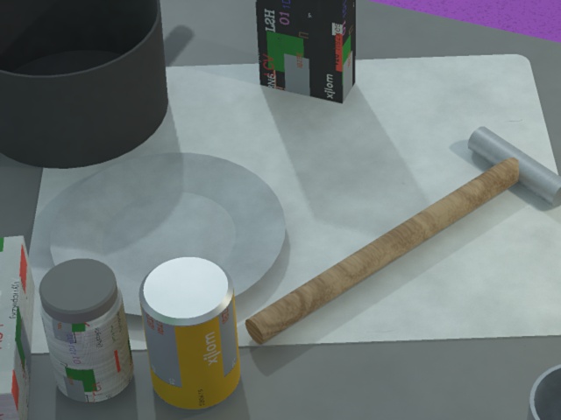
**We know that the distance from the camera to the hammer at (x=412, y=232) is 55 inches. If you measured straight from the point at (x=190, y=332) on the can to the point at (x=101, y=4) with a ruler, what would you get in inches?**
23.2 inches

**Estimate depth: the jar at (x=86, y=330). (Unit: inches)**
47.4 inches

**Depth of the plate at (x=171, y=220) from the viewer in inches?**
57.3 inches

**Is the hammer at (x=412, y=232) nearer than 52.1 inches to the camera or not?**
No

